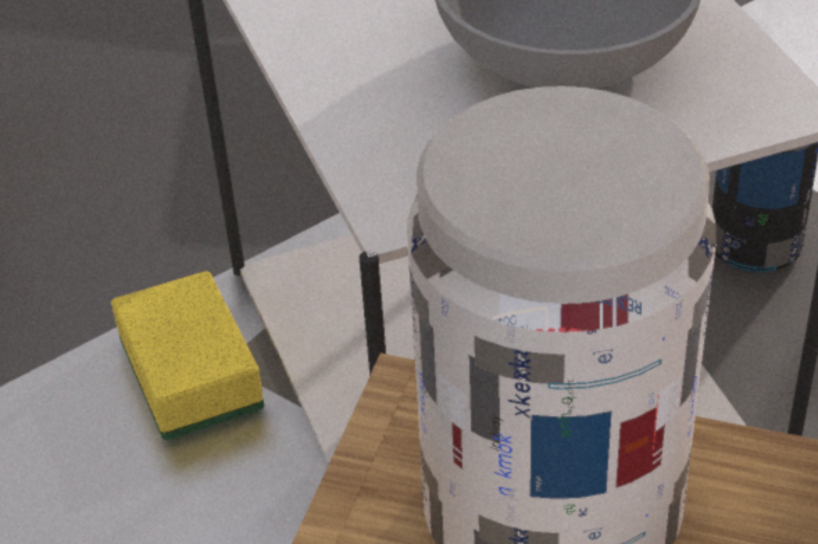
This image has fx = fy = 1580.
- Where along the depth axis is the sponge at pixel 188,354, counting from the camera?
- 93.6 cm
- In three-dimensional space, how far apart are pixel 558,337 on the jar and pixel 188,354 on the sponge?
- 56.4 cm
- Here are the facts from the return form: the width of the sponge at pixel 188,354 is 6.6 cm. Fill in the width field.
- 6.6 cm
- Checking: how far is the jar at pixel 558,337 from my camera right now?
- 41.2 cm
